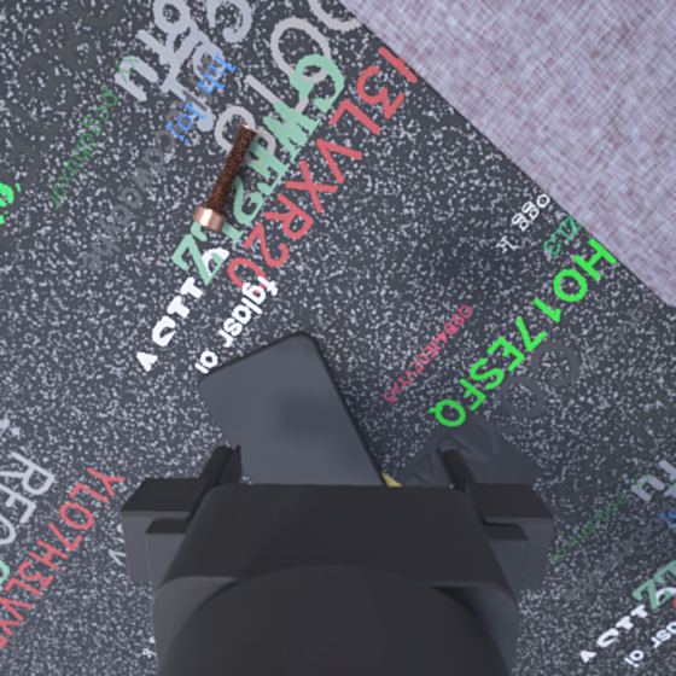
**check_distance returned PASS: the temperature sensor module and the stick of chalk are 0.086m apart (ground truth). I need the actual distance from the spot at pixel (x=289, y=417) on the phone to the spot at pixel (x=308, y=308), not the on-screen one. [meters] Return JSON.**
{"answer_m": 0.07}

